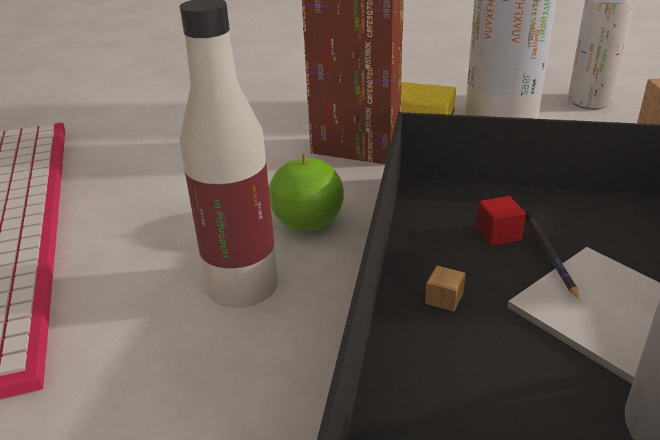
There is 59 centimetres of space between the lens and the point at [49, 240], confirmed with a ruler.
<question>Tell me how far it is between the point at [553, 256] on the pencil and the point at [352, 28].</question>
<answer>about 29 centimetres</answer>
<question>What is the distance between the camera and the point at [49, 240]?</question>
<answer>59 centimetres</answer>
